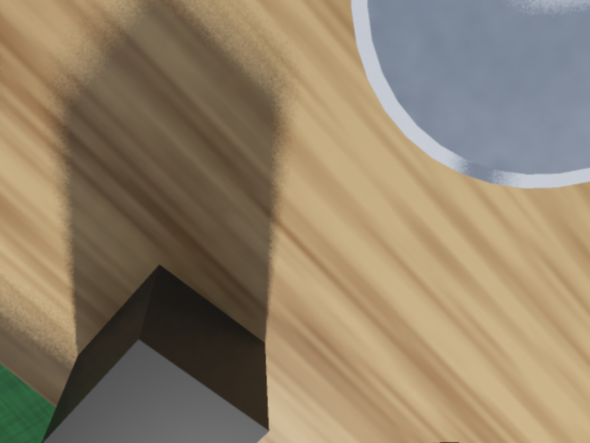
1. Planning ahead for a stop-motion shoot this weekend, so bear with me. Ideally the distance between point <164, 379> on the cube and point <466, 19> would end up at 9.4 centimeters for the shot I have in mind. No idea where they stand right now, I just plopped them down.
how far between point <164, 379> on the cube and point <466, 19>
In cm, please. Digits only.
10
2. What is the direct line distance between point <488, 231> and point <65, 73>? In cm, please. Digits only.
10.8
